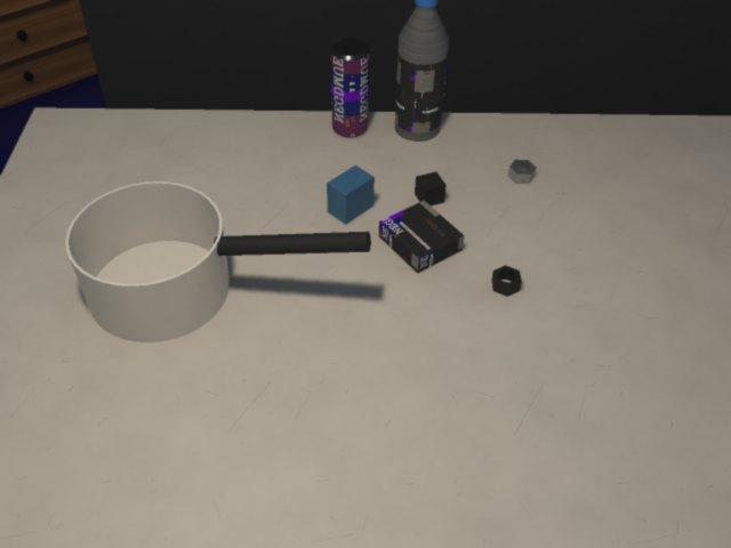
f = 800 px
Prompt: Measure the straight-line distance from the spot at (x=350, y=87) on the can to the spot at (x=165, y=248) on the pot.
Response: Close to 338mm.

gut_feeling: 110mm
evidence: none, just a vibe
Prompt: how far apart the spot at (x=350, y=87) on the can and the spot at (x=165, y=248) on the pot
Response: It's about 338mm.

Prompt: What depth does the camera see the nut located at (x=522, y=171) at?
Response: 1096mm or so.

